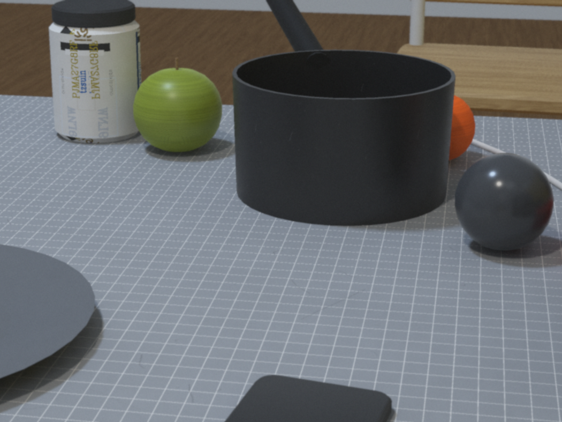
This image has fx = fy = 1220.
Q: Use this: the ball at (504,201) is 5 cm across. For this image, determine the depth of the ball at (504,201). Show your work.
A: True size = 5.0 cm (your figure)
Endpoints: (454, 201), (553, 201)
Size in pixels = 553 − 454 = 99 px
Depth = focal length × true size ÷ size in pixels = 1220 × 5.0 ÷ 99 = 61.6 cm
